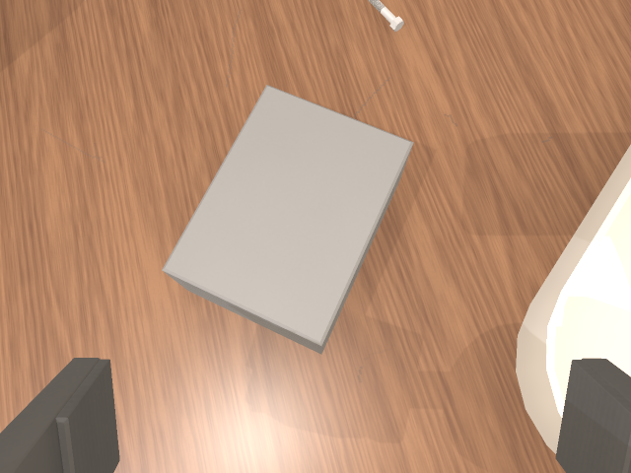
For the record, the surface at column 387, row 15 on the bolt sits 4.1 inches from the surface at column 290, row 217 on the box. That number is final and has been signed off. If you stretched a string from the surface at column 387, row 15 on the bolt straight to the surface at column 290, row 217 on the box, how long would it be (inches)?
4.1 inches
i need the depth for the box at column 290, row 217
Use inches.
5.6 inches
